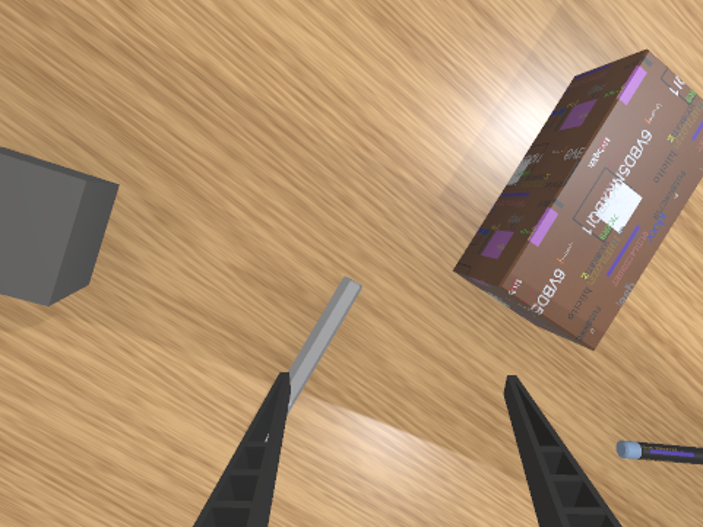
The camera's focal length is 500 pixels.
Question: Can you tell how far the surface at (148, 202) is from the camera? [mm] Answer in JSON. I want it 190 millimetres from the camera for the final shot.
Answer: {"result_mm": 198}

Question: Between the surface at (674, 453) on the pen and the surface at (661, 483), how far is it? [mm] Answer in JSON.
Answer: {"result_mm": 23}

